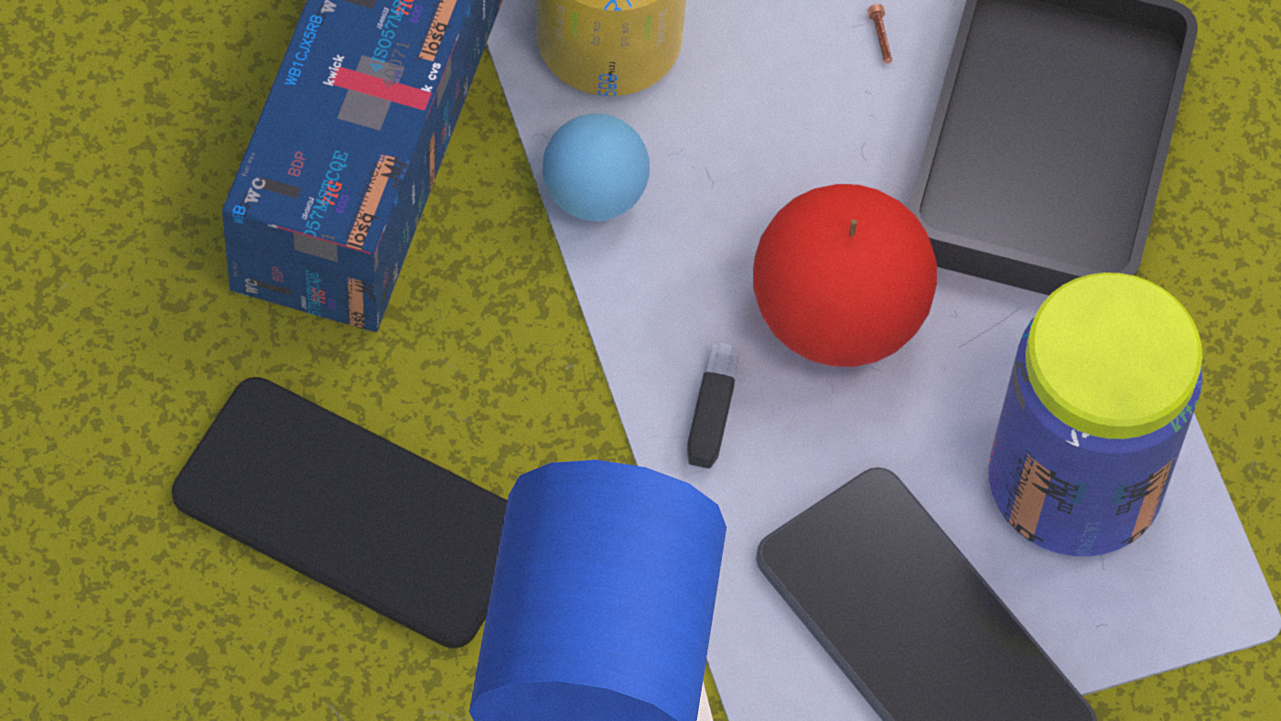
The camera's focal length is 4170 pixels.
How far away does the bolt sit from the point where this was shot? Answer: Approximately 1.85m
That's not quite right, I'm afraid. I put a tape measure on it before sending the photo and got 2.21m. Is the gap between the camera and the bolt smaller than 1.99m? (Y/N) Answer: N
